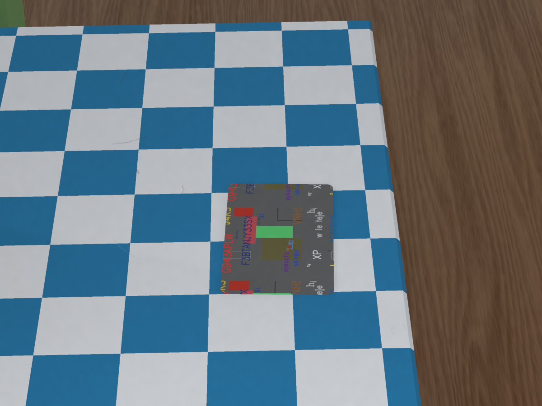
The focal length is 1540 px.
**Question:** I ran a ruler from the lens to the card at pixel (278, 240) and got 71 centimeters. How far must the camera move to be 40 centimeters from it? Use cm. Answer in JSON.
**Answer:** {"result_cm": 31}

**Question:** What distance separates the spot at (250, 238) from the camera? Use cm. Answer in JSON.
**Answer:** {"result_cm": 71}

